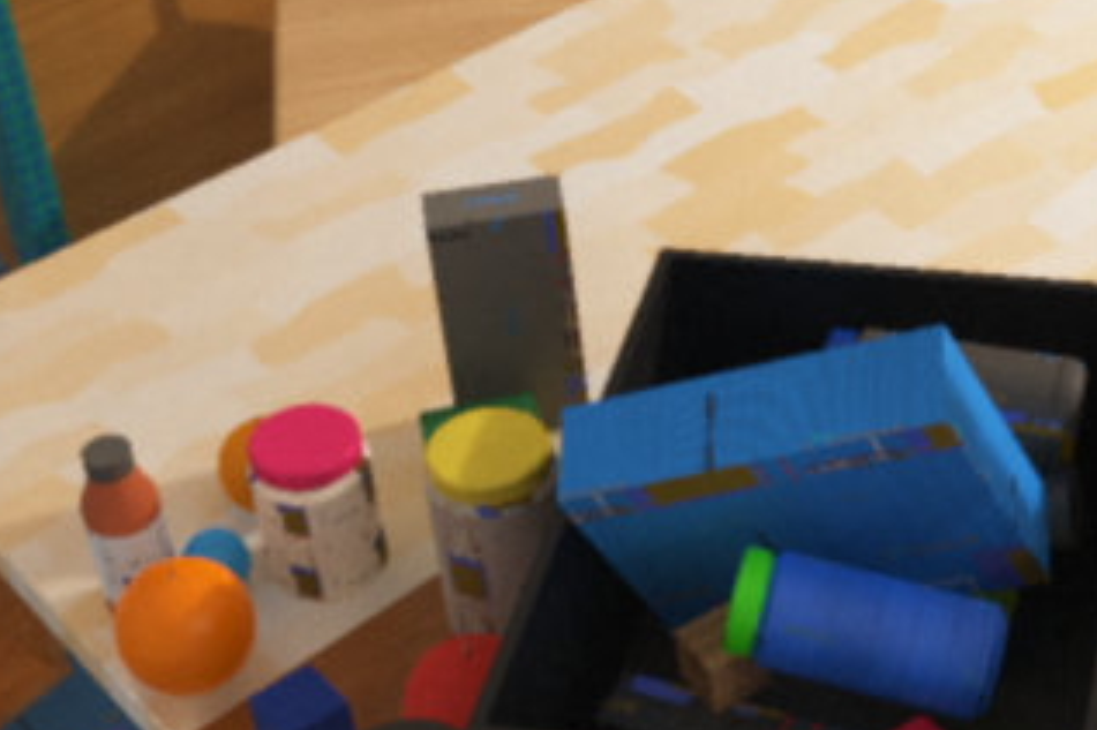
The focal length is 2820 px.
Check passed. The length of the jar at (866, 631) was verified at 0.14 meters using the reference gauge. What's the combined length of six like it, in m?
0.84
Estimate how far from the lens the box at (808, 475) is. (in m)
1.49
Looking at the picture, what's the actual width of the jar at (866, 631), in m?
0.06
